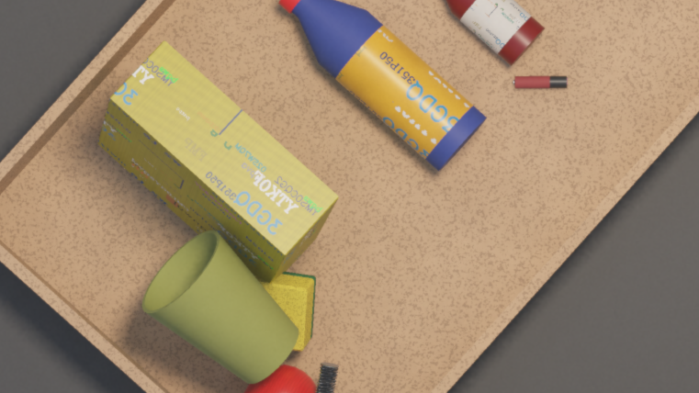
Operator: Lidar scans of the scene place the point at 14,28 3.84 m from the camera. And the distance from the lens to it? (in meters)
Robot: 3.84
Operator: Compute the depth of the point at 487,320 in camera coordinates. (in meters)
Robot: 3.81
